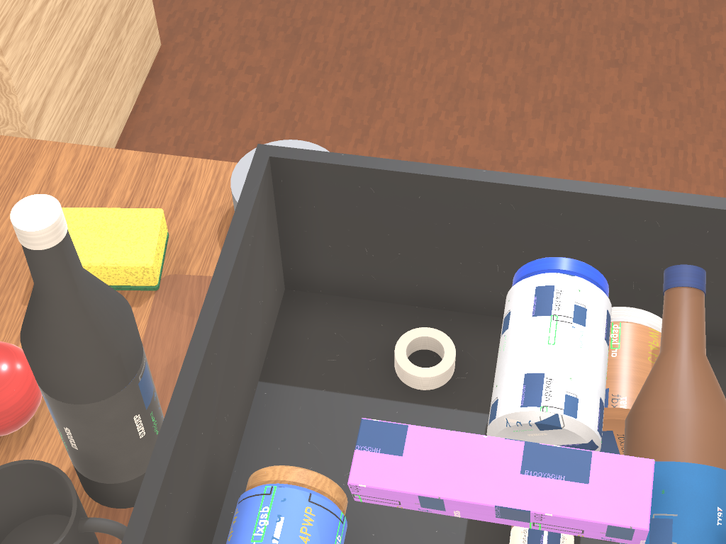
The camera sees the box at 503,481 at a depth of 0.721 m.
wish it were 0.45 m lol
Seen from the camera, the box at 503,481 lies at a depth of 0.721 m.
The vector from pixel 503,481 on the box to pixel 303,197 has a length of 0.305 m.
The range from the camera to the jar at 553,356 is 0.783 m.
